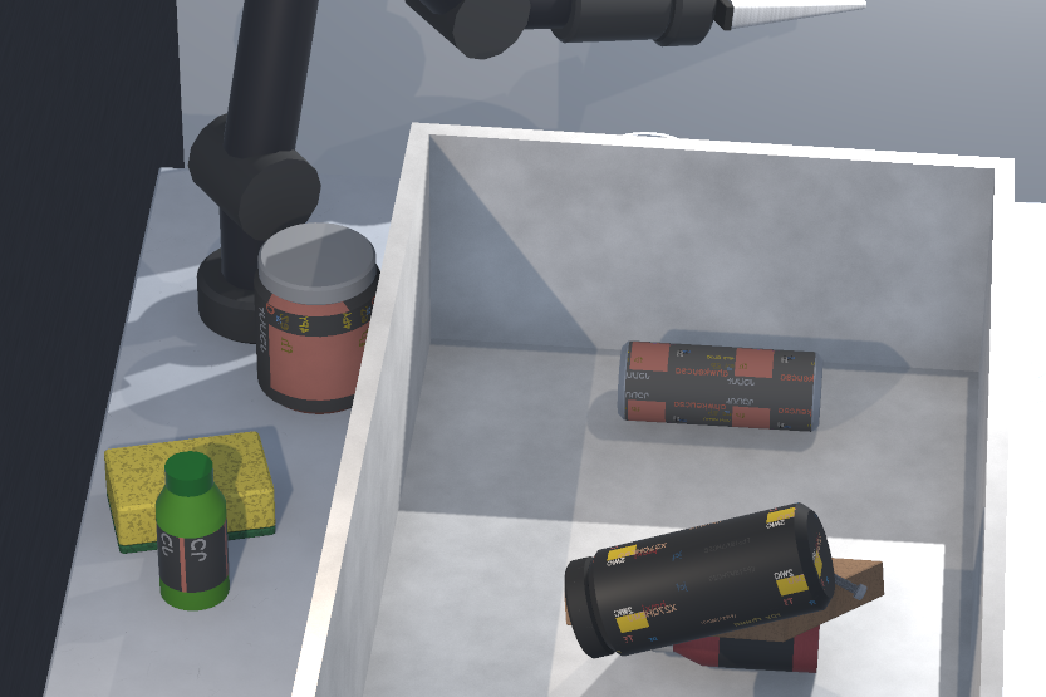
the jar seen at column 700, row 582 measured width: 0.06 m.
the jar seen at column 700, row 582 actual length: 0.16 m.
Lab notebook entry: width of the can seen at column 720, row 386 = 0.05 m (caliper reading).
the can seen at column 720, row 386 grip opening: 0.05 m.
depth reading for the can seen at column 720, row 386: 2.98 m.
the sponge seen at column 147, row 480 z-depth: 2.89 m.
